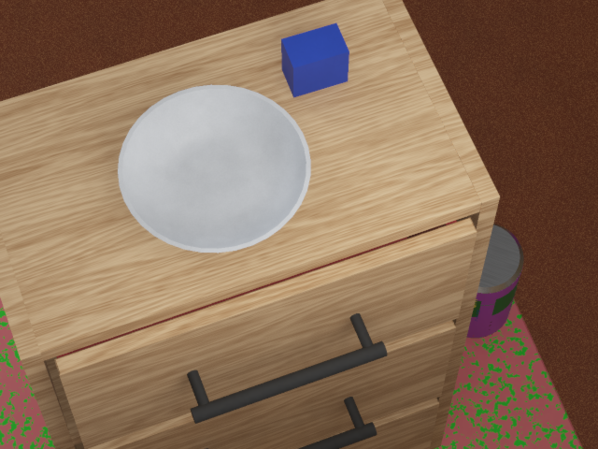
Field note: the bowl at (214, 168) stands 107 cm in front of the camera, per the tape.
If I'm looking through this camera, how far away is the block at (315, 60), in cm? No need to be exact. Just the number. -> 107
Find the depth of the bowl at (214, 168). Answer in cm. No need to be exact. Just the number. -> 107
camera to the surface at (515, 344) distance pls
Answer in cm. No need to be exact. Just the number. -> 155
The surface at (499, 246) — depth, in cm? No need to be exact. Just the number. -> 147
